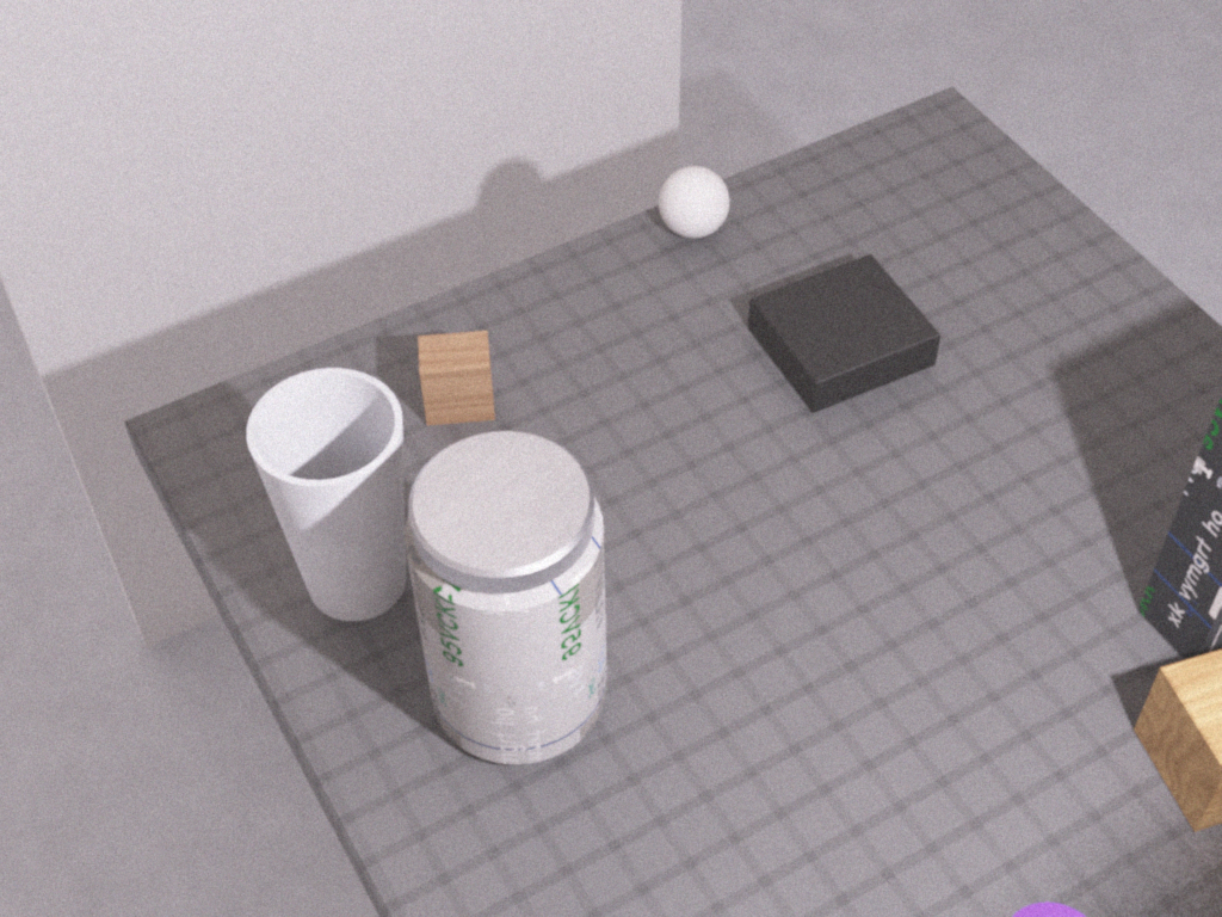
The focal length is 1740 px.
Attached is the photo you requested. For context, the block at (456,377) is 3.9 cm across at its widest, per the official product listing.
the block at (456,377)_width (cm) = 3.9
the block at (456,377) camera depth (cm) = 98
